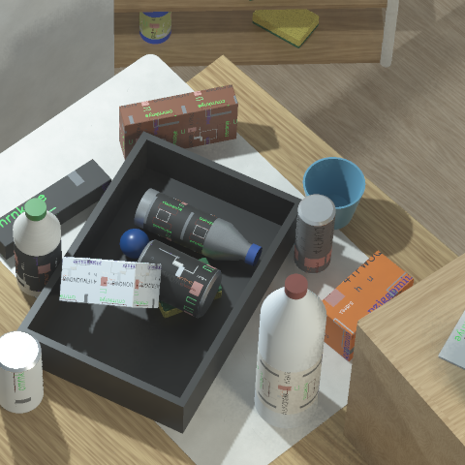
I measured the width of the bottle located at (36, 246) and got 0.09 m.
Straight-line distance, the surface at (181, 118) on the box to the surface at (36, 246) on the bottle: 0.45 m.
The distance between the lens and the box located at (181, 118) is 5.64 m.
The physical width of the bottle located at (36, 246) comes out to 0.09 m.
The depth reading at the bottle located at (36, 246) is 5.4 m.
